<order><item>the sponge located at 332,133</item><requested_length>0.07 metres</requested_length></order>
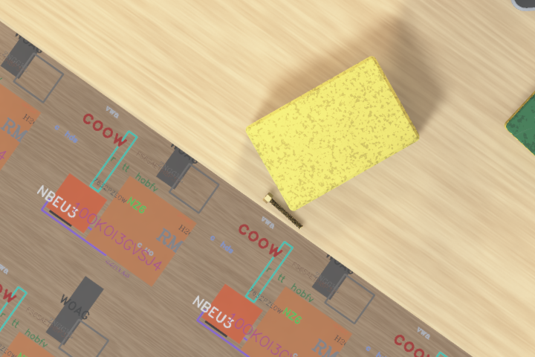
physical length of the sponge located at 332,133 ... 0.1 metres.
